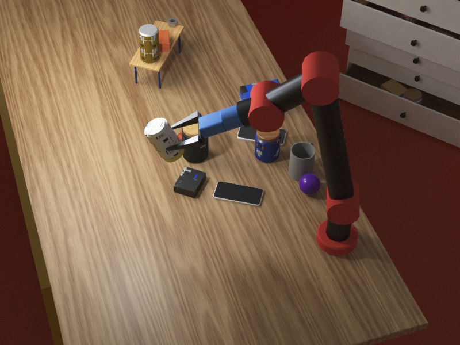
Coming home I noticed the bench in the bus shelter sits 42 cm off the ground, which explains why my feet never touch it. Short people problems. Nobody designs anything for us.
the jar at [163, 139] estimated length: 13 cm
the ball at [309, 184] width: 6 cm
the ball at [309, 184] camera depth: 267 cm
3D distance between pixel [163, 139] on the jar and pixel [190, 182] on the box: 42 cm
